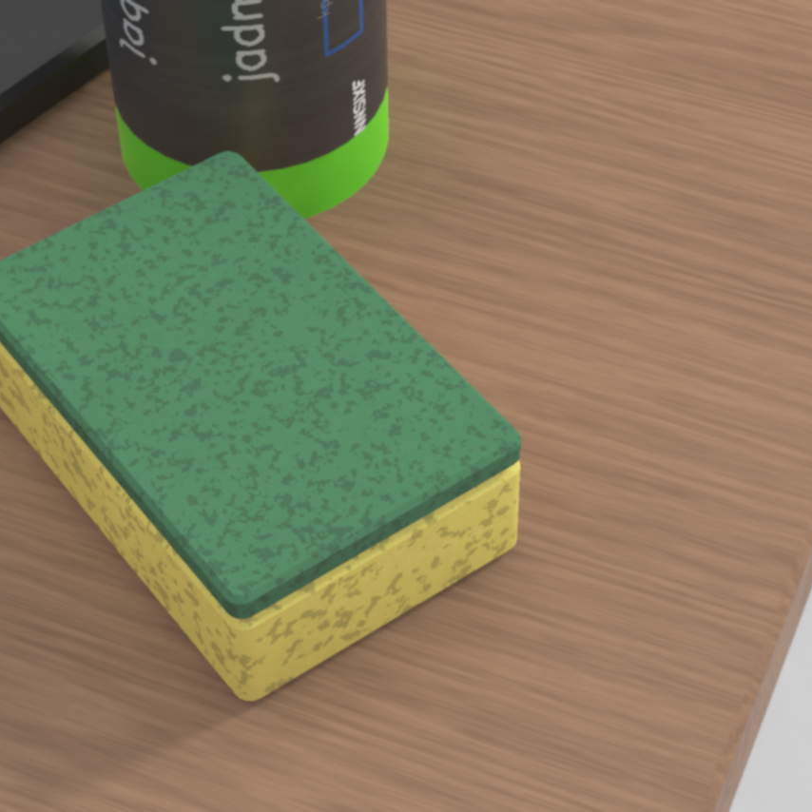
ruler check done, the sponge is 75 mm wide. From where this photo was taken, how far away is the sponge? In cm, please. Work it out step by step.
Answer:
Actual size ≈ 7.5 cm, as given
Endpoints: (99, 527), (381, 296)
Size in the image = √((381 - 99)² + (527 - 296)²) = 365 px
Focal length ≈ 2330 px
Distance from the camera = focal length × actual size / size in the image = 2330 × 7.5 / 365 = 47.9 cm
